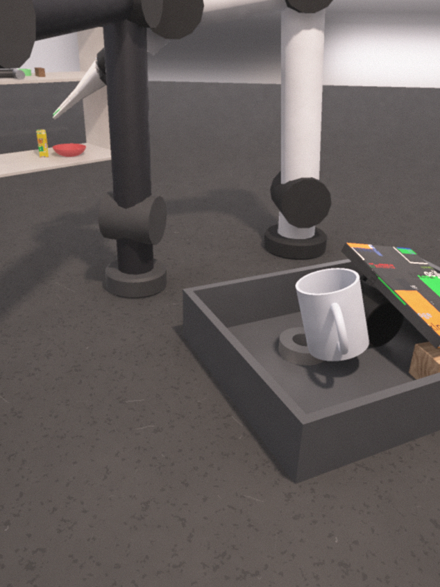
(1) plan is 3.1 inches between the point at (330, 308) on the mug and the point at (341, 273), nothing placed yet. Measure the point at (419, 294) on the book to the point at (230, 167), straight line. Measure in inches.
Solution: Around 43.8 inches.
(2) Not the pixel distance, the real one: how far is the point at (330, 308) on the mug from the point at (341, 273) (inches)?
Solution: Close to 2.9 inches.
